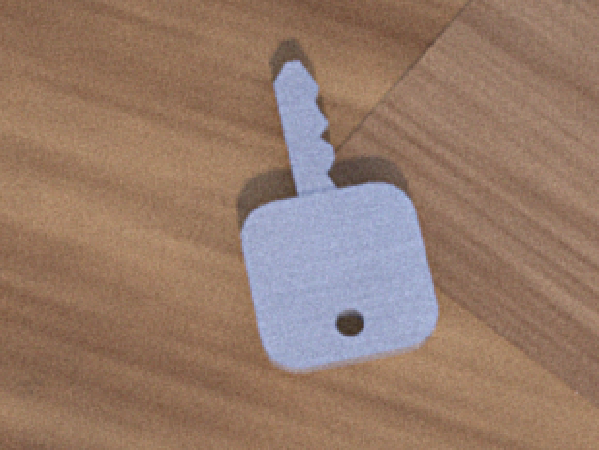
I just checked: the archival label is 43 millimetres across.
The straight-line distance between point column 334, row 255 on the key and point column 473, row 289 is 20 millimetres.
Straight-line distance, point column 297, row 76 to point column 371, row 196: 22 millimetres.
